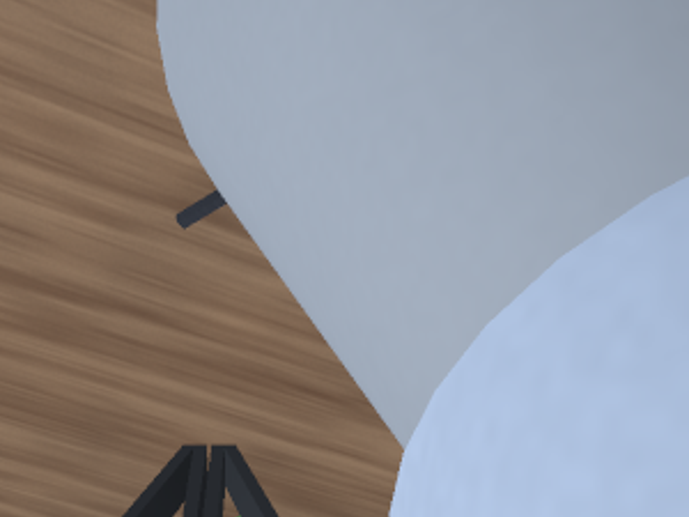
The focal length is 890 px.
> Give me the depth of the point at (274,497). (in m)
around 0.26 m
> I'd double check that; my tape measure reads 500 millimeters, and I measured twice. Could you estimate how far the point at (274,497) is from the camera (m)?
0.5 m
